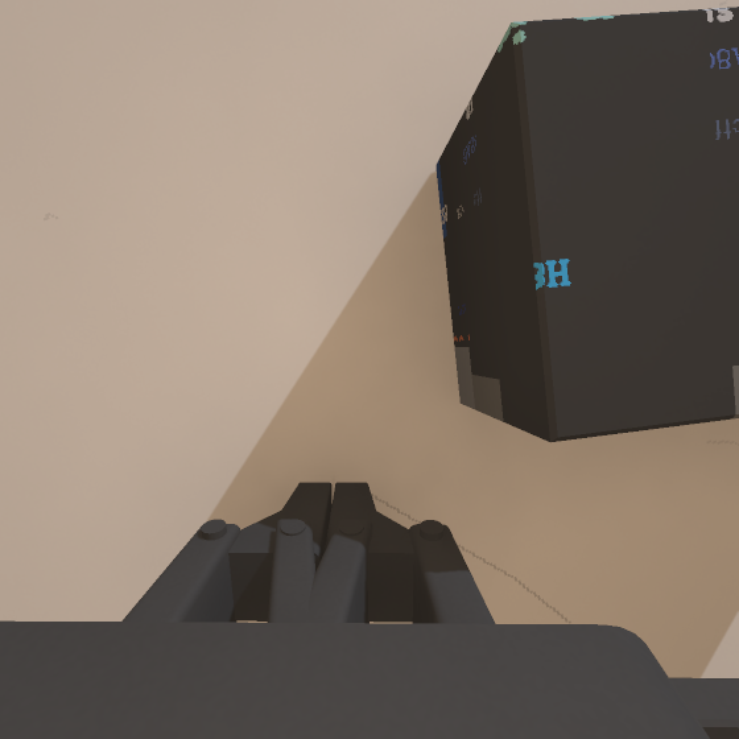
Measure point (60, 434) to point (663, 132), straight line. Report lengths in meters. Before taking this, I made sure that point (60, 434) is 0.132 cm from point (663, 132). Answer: Roughly 0.132 m. The 0.132 cm figure must have the wrong number or unit.
